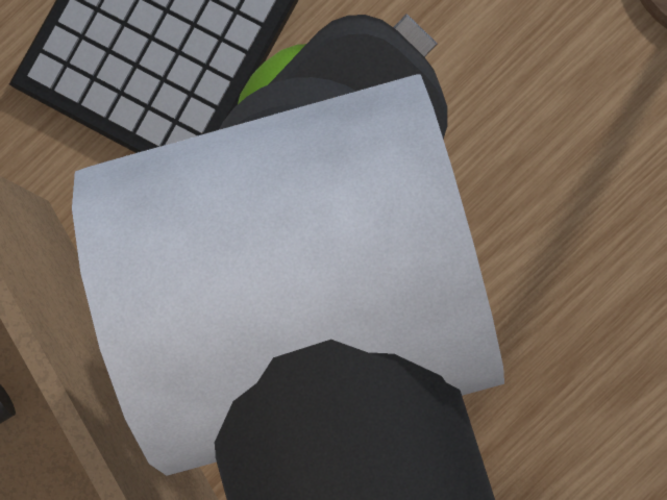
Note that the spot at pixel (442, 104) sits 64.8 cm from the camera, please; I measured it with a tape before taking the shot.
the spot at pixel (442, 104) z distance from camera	64.8 cm
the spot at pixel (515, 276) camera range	103.9 cm
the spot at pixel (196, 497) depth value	96.5 cm
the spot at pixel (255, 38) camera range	105.3 cm
